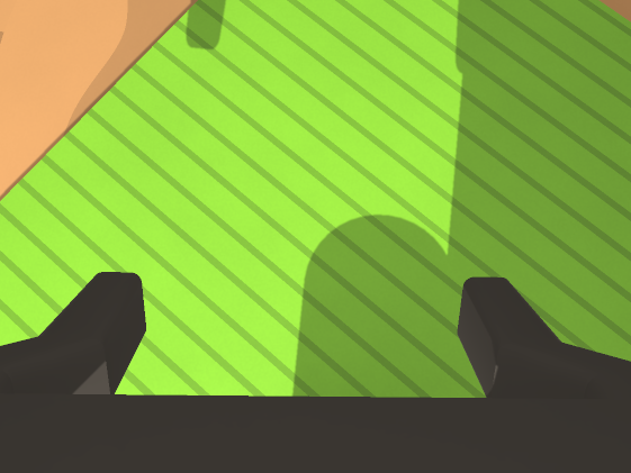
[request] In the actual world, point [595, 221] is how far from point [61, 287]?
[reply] Roughly 0.149 m.
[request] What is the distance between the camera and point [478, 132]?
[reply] Point [478, 132] sits about 0.17 m away.
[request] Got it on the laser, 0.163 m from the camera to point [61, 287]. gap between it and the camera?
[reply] That's 0.163 m.
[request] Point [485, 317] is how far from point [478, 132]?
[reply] 0.078 m
